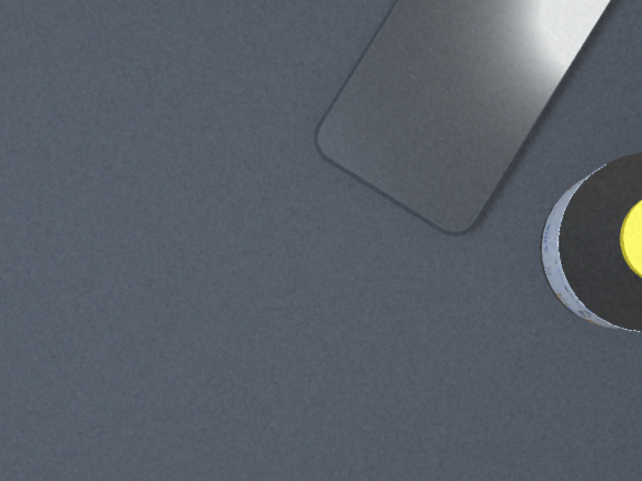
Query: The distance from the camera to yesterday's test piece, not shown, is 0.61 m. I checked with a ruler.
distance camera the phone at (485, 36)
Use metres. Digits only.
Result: 1
